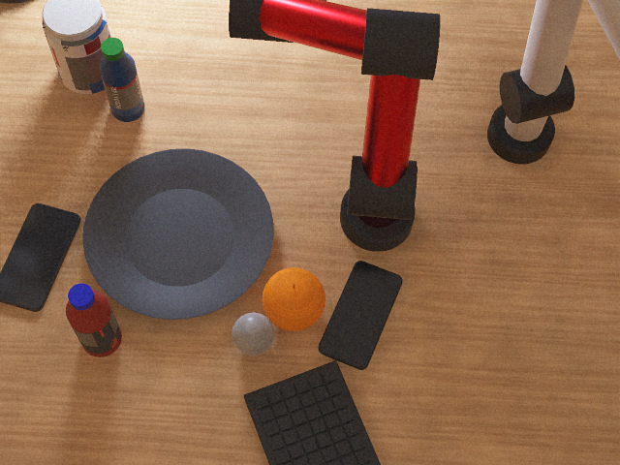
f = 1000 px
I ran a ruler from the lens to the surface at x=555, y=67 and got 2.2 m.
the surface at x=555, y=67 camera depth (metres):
2.2
